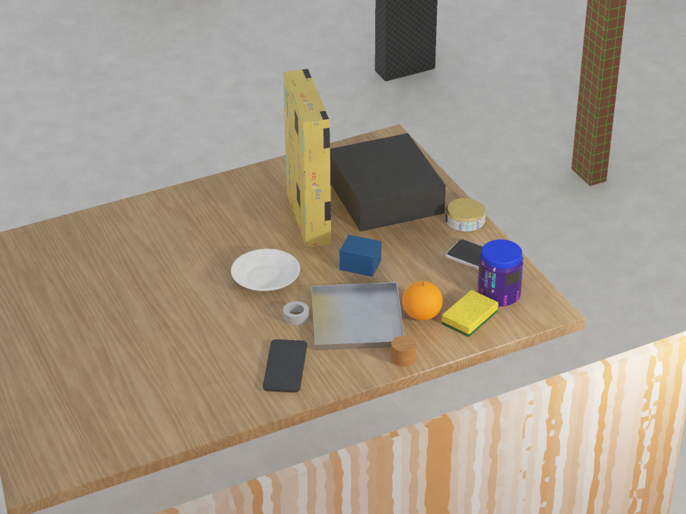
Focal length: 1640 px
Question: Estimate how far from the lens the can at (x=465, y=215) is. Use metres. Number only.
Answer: 3.47

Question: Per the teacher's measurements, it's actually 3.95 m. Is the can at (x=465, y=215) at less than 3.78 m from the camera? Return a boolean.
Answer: False

